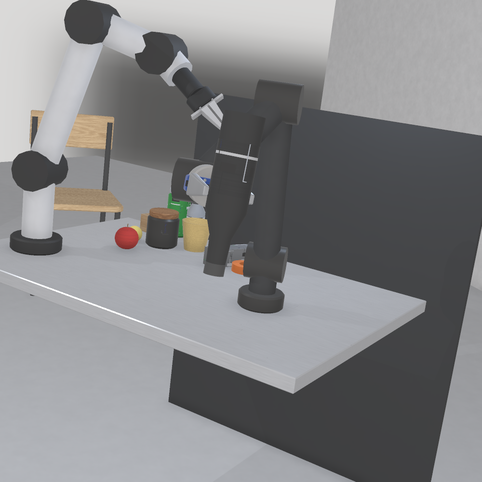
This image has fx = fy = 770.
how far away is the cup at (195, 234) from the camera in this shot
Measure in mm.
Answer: Approximately 2015 mm.
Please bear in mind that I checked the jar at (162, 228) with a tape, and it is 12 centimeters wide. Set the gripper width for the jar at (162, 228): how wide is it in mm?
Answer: Using the given value, 120 mm.
